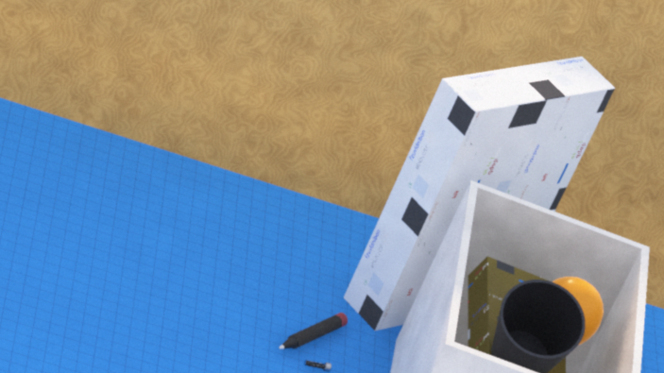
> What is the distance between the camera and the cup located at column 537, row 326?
3.45 metres
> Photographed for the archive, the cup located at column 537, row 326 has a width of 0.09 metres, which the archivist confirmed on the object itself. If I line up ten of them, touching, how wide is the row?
0.9 metres
